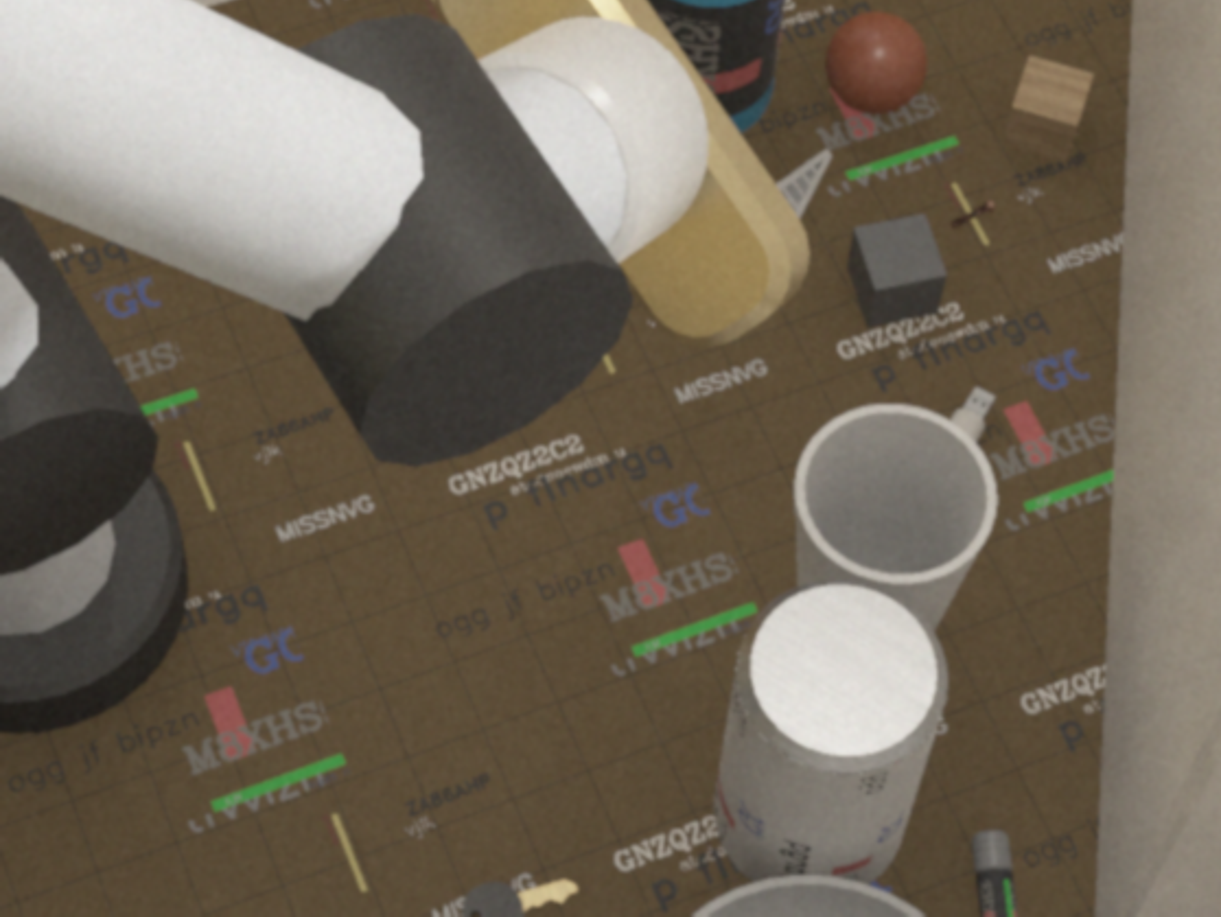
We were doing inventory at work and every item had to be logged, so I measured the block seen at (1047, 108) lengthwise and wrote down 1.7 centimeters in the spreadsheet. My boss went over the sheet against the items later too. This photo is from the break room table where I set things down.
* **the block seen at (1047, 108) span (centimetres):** 1.7
